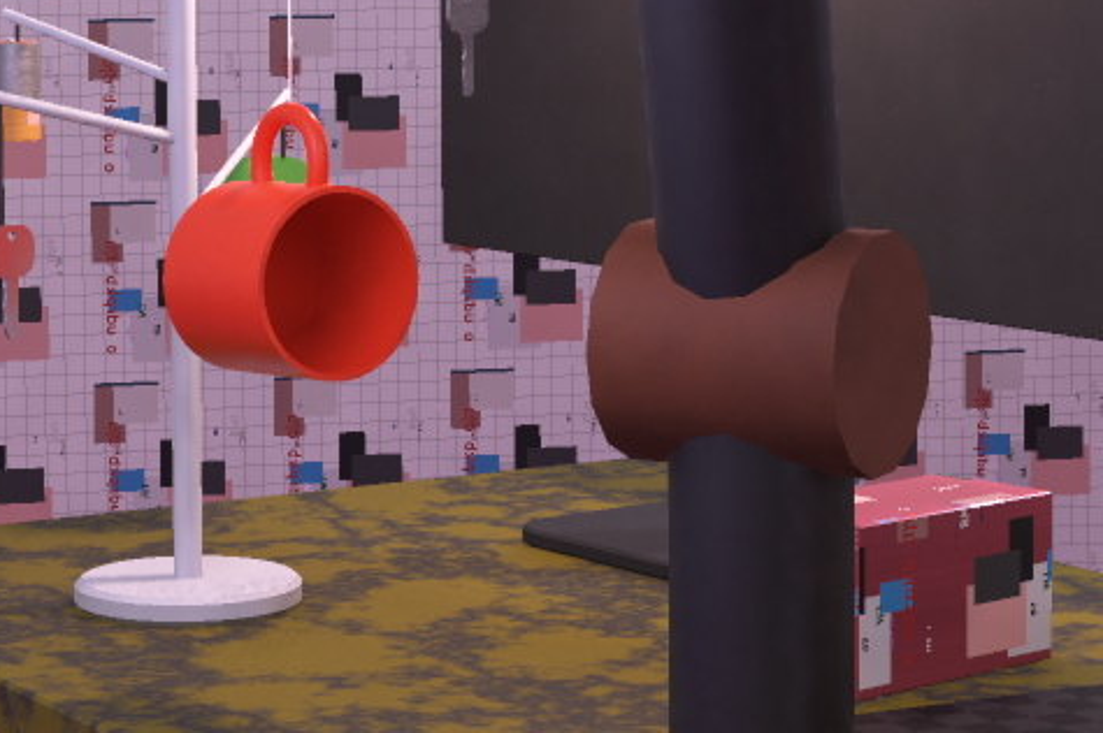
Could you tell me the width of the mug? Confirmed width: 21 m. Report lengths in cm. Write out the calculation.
21 m can't be right, so I'll go by the picture.
Depth ≈ 178.6 cm
Opposite edges: (211, 191), (382, 362)
Size in pixels = √((382 - 211)² + (362 - 191)²) = 242 px
Focal length ≈ 3970 px
True size = depth × size in pixels / focal length = 178.6 × 242 / 3970 = 10.9 cm
